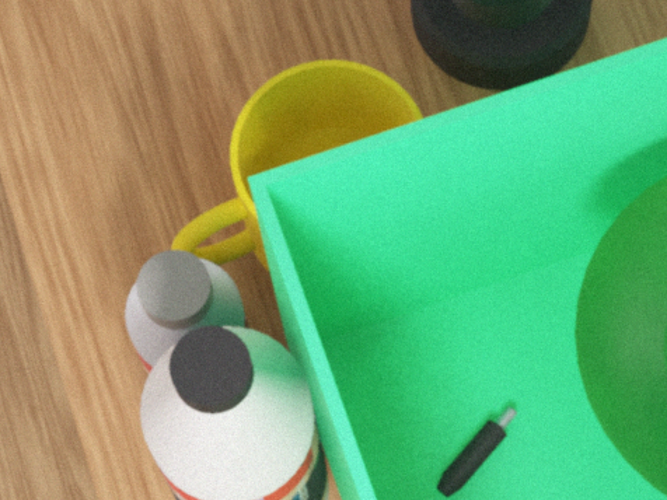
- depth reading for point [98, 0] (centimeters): 111.7
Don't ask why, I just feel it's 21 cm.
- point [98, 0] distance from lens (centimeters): 111.7
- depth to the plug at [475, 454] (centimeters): 102.3
